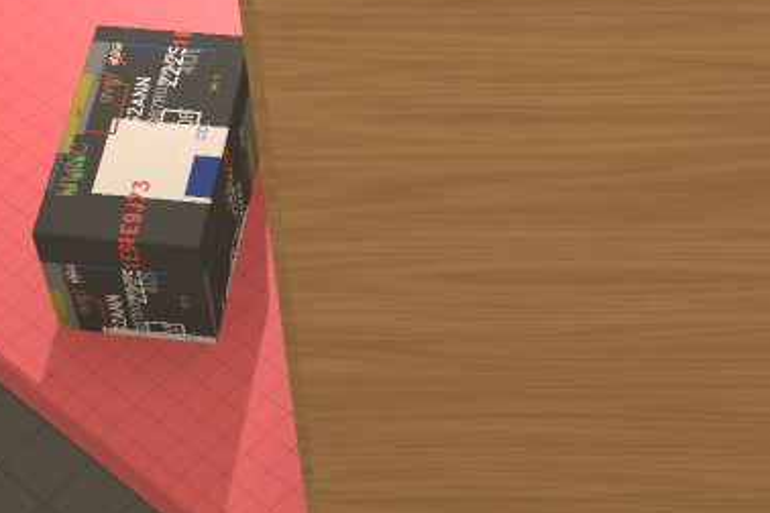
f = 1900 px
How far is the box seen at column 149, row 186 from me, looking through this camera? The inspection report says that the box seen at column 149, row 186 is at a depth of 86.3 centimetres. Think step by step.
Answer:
Distance from the camera = 86.3 cm (given)
No estimate is needed, so the answer is 86.3 cm.
